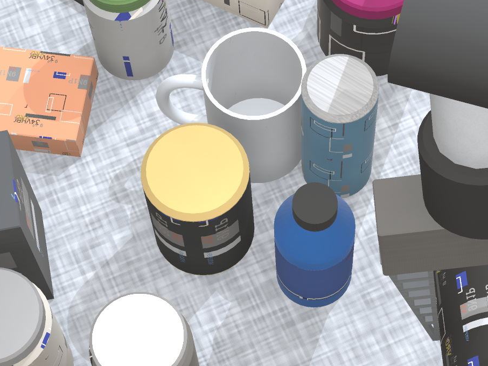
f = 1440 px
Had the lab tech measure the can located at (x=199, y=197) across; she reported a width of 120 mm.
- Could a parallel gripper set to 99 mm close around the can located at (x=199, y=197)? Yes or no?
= no
